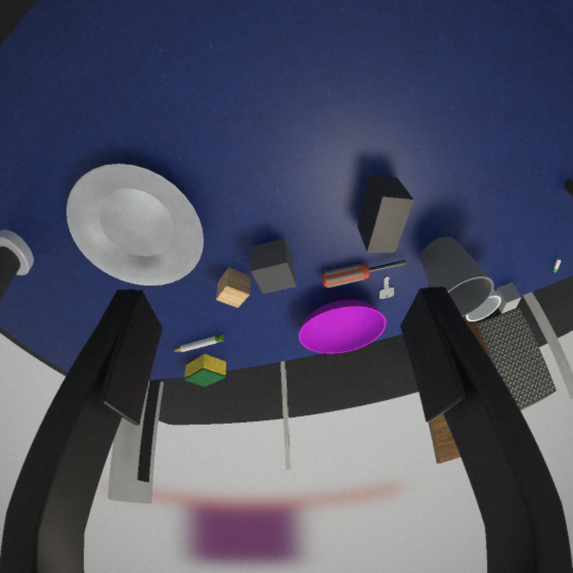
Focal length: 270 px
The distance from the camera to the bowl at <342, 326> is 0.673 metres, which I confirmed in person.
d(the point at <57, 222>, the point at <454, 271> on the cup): 0.721 metres.
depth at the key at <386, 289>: 0.568 metres.
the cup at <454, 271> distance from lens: 0.399 metres.
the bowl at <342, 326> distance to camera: 0.673 metres.
